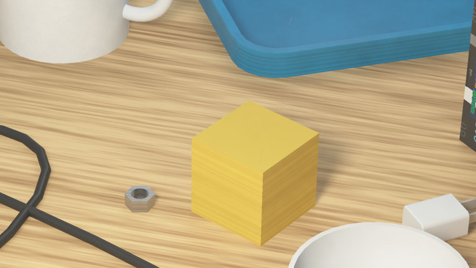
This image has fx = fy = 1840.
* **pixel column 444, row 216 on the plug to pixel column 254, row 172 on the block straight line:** 4.7 inches
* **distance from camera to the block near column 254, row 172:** 42 inches
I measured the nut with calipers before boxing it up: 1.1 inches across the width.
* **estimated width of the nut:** 1.1 inches
